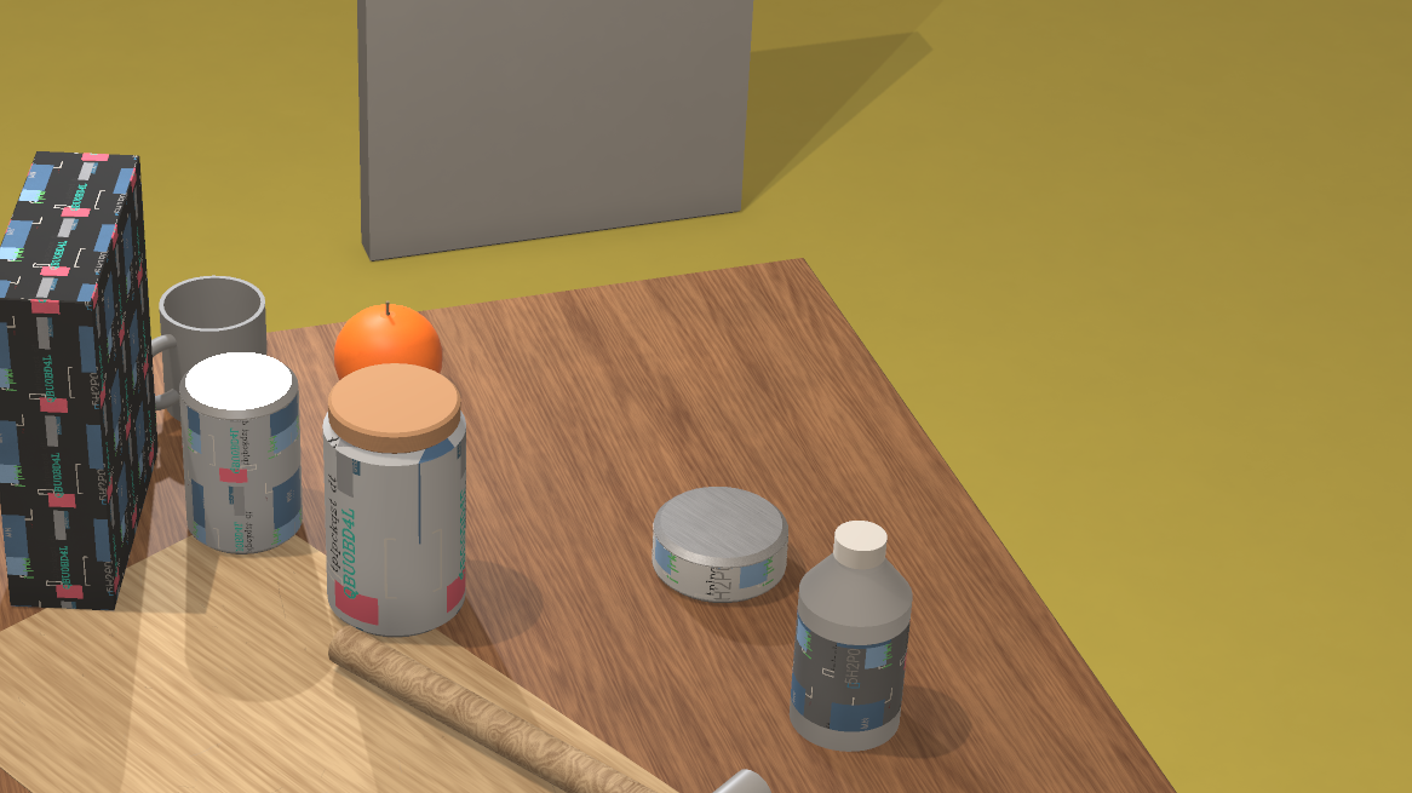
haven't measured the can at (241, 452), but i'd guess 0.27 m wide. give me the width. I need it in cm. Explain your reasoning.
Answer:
Distance ≈ 197.8 cm
Edge pixels: (183, 455), (299, 451)
Size in the image = √((299 - 183)² + (455 - 451)²) = 116 px
Focal length ≈ 3170 px
Physical size = distance × size in the image / focal length = 197.8 × 116 / 3170 = 7.2 cm
